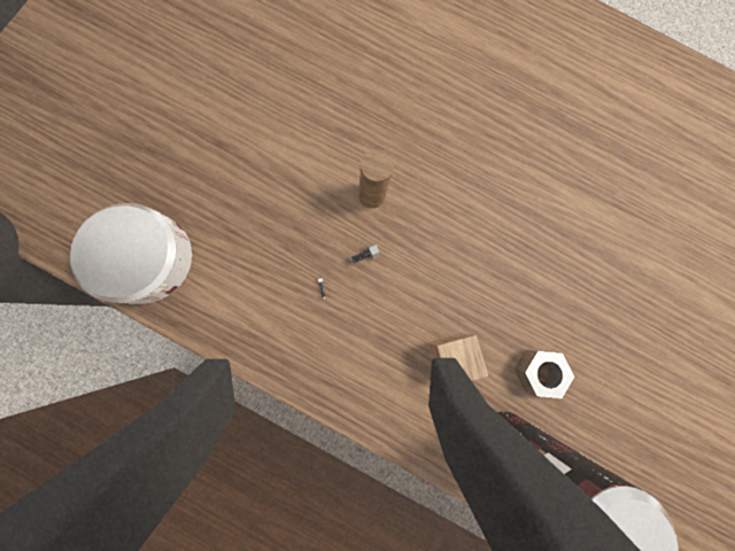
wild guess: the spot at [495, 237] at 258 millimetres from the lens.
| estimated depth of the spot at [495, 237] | 309 millimetres |
